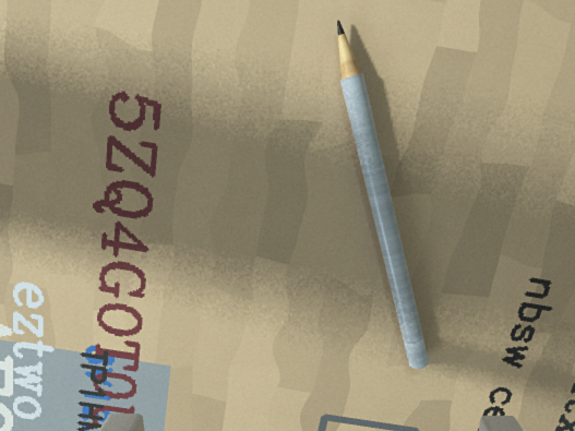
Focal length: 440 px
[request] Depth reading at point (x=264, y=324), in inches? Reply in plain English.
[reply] The distance from the camera to point (x=264, y=324) is 7.3 inches.
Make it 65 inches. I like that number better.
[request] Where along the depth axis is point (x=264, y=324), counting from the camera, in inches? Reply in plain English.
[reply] Seen from the camera, point (x=264, y=324) lies at a depth of 7.3 inches.
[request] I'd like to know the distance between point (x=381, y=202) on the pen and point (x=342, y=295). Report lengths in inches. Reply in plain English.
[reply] Point (x=381, y=202) on the pen and point (x=342, y=295) are 1.7 inches apart.
